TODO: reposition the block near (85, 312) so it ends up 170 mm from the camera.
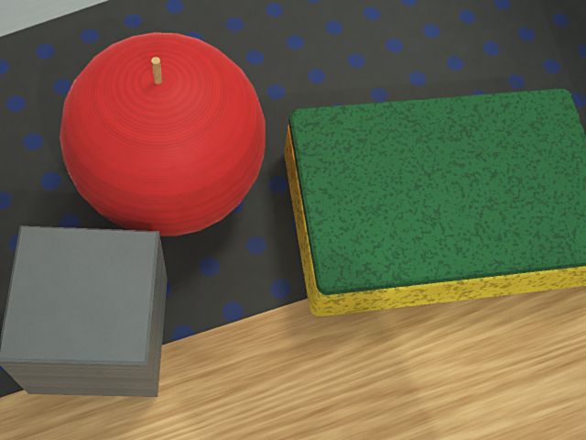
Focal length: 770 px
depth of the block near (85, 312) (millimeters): 227
